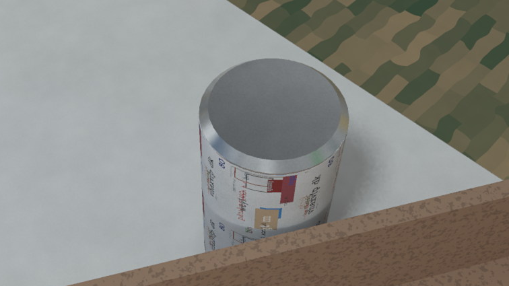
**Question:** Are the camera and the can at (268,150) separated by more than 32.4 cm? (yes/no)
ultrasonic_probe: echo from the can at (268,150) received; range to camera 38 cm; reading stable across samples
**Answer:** yes

